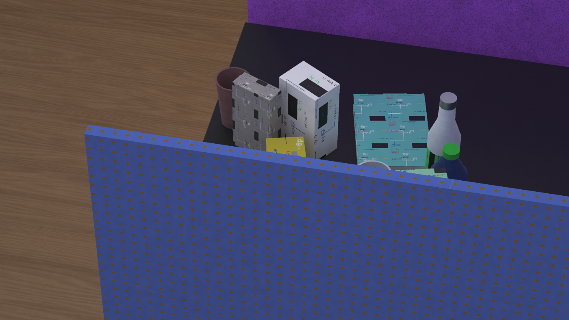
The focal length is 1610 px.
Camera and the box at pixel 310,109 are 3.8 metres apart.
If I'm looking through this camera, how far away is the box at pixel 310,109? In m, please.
3.8
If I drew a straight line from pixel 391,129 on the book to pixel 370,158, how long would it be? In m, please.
0.12
